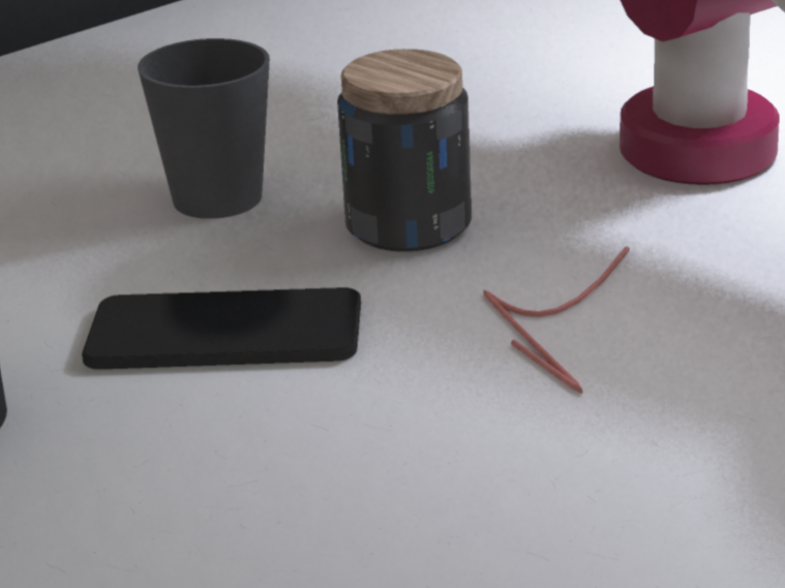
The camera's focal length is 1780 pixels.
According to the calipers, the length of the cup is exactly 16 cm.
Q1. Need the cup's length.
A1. 16 cm.

